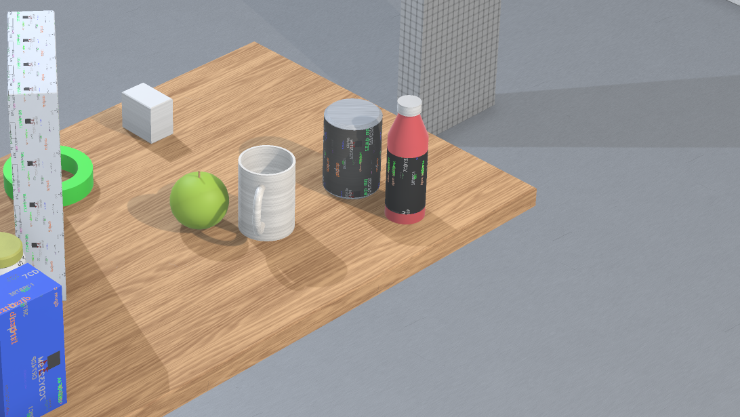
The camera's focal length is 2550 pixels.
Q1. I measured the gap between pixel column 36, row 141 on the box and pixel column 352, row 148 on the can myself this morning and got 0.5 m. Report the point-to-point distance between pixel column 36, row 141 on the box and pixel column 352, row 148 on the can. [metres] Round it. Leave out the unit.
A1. 0.5

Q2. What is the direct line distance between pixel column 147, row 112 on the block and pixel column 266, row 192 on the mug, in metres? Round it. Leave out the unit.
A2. 0.3

